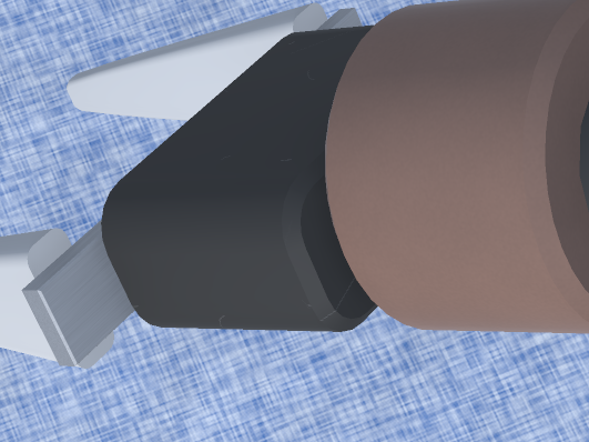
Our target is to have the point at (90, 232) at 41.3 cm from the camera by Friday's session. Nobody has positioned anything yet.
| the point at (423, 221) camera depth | 44.6 cm |
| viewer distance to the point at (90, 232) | 50.1 cm |
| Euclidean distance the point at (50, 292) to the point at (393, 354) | 41.8 cm |
